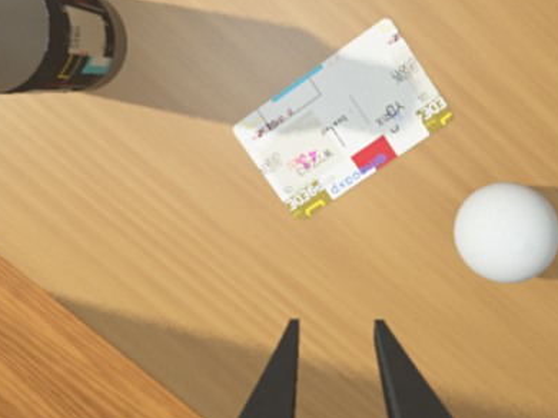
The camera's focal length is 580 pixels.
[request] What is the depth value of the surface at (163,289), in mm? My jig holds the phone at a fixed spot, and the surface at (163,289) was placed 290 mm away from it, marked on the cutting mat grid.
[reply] 290 mm.
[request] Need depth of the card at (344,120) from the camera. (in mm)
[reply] 263 mm.
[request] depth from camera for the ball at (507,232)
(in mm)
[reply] 226 mm.
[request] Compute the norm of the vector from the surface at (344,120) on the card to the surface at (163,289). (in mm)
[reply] 121 mm.
